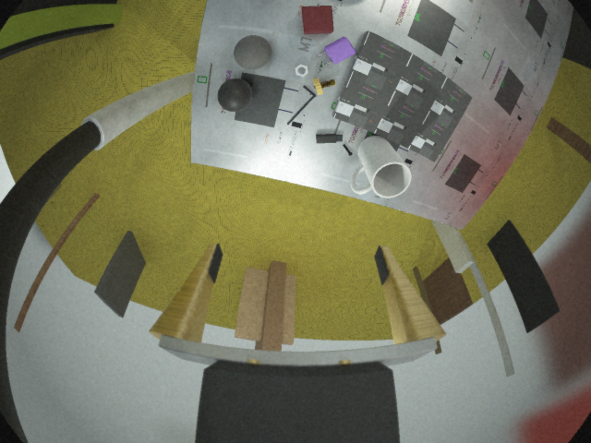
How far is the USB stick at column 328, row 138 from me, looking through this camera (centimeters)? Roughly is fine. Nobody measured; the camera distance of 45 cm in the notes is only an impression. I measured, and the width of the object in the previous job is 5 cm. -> 37 cm
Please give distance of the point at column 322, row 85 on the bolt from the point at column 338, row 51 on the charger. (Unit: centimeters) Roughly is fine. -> 6 cm
